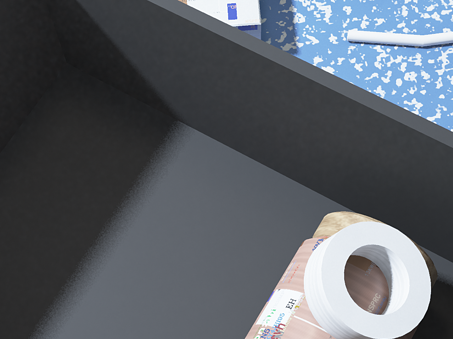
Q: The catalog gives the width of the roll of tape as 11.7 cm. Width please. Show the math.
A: True size = 11.7 cm, as given
There's nothing to calculate: the width is 11.7 cm.
